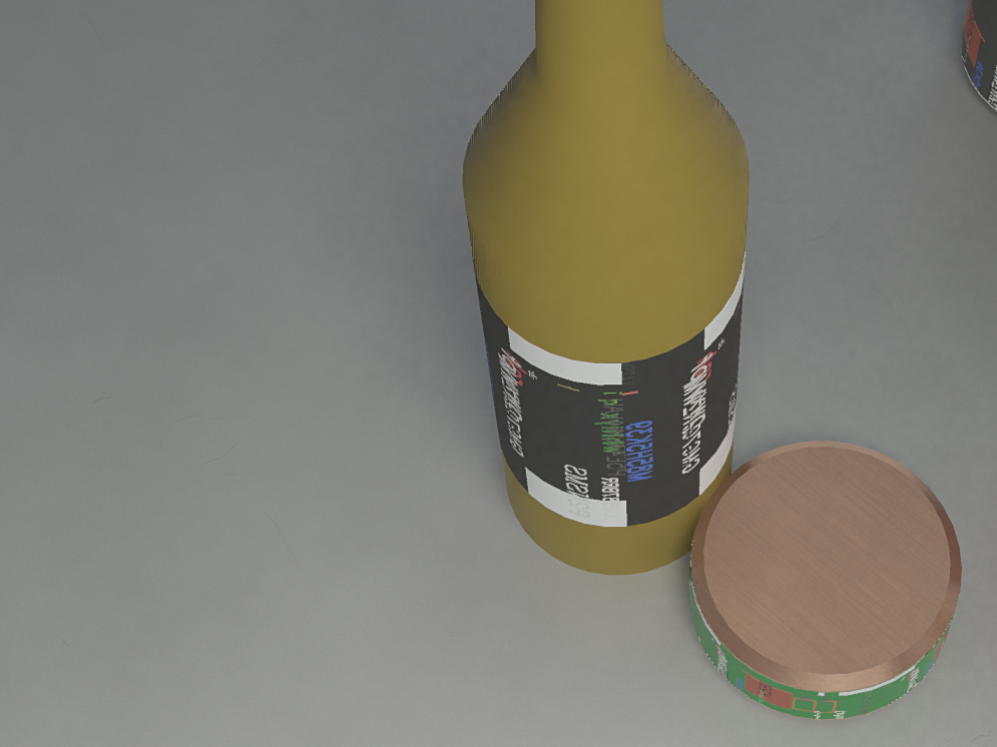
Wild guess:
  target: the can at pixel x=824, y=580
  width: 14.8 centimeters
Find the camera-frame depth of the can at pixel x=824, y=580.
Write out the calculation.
Physical size ≈ 8.4 cm
Edges: (689, 580), (960, 580)
Size in pixels = 960 − 689 = 271 px
Focal length ≈ 2280 px
Distance from the camera = focal length × physical size ÷ size in pixels = 2280 × 8.4 ÷ 271 = 70.7 cm
